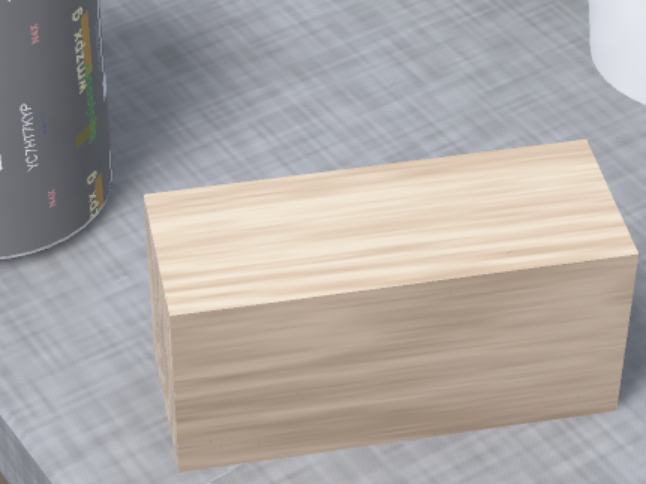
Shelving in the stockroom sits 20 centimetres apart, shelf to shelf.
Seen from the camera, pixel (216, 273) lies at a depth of 50 centimetres.
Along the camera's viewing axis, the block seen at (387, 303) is 50 centimetres out.
